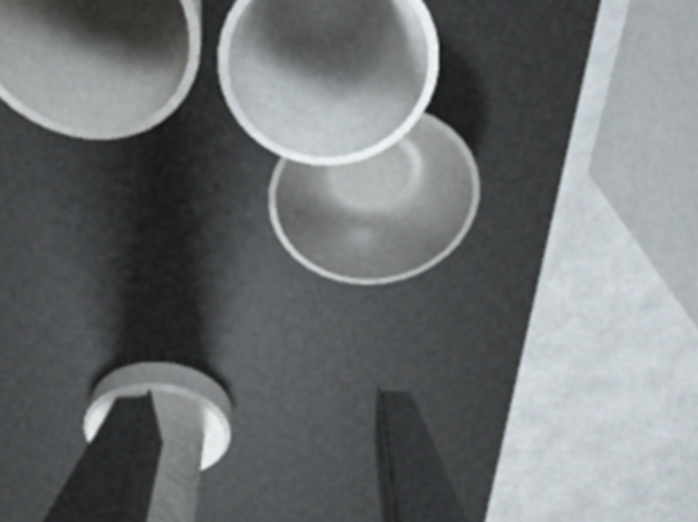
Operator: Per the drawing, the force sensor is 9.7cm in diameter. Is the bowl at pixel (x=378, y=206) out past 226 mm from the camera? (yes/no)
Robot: Yes
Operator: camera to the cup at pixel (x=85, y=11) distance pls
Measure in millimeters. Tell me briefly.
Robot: About 261 mm.
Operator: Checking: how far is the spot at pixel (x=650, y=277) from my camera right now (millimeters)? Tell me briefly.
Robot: 1235 mm from the camera.
